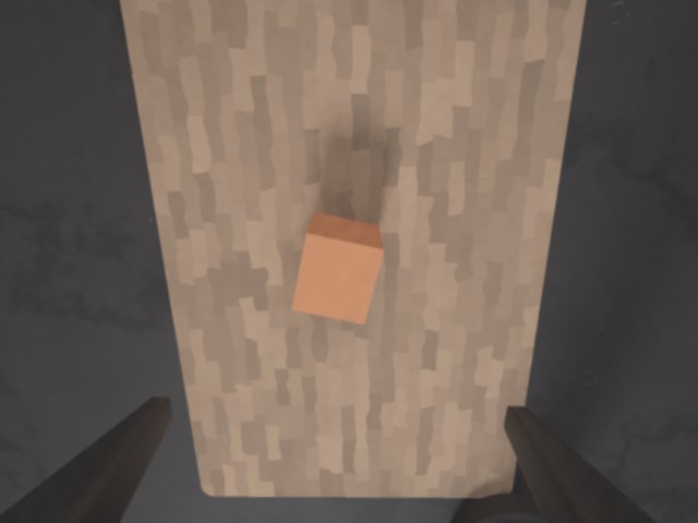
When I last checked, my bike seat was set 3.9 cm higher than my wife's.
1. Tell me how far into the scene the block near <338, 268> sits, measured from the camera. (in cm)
21.4
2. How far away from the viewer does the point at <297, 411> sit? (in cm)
30
